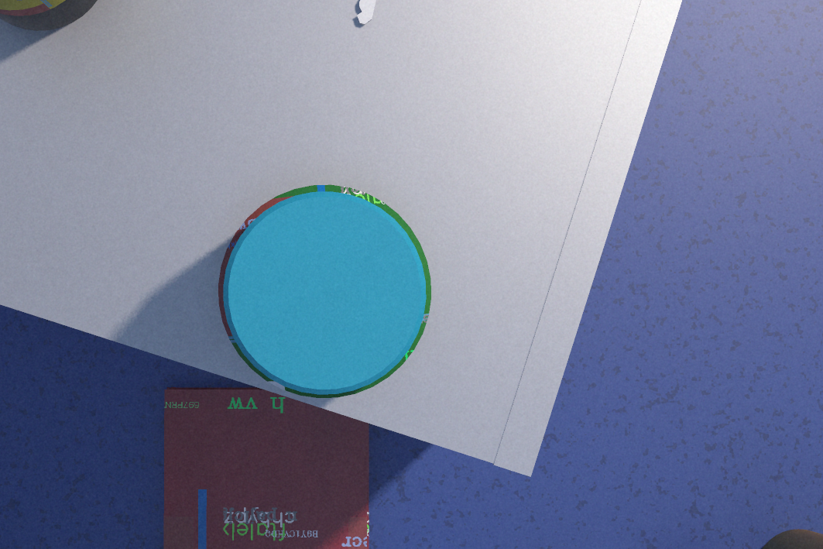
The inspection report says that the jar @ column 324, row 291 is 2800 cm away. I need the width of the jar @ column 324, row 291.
About 7.7 cm
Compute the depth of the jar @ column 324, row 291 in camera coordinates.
Roughly 51.6 cm. The 2800 cm figure must have the wrong number or unit.
